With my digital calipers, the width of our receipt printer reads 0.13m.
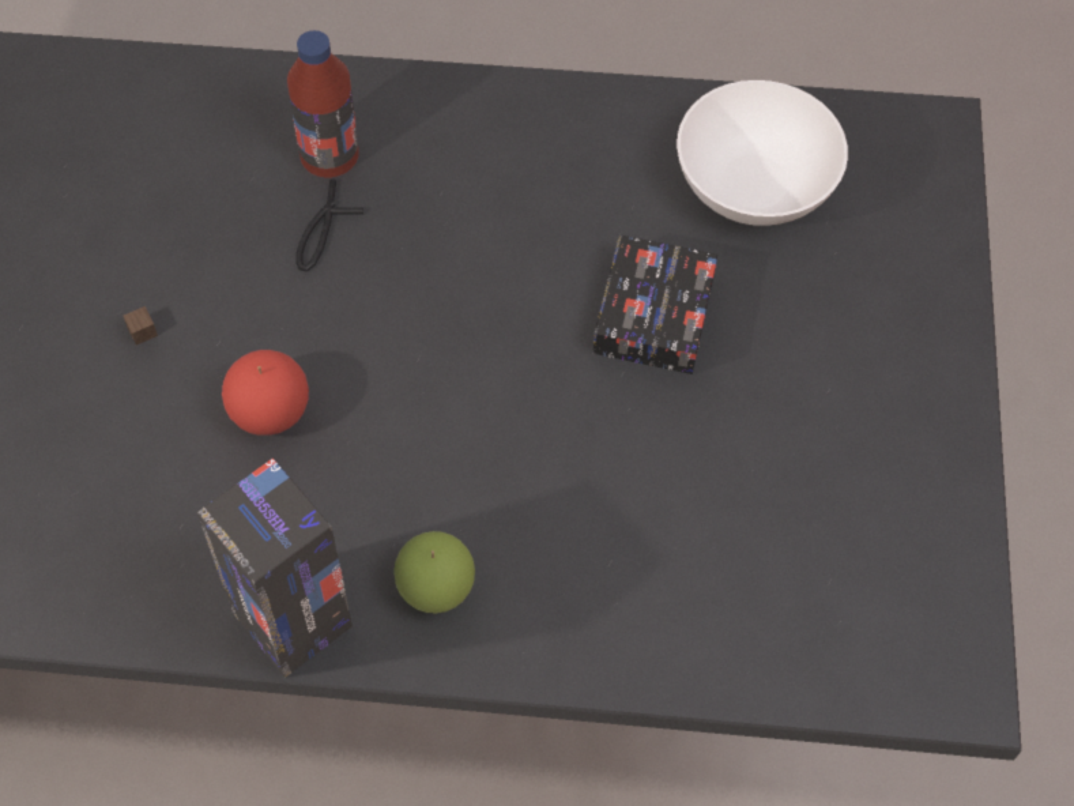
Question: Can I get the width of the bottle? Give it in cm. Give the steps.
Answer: Depth: about 163.2 cm
Edge pixels: (291, 108), (352, 98)
Apparent span = sqrt((352 - 291)^2 + (108 - 98)^2) = 62 px
Focal length: about 1740 px
Actual span = depth * apparent span / focal length = 163.2 * 62 / 1740 = 5.8 cm
